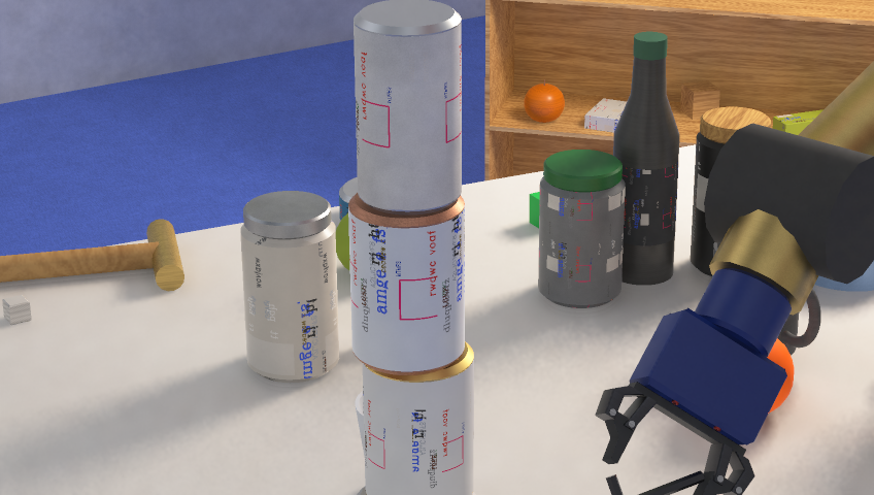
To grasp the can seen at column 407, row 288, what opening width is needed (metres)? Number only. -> 0.07
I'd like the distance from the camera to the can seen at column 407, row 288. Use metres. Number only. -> 1.21
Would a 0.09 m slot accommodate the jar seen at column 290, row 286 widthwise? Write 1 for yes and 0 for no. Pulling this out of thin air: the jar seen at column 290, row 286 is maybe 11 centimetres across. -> 1.
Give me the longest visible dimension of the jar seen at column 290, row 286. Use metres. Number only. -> 0.16
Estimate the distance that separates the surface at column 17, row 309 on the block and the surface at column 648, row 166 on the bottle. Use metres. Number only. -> 0.58
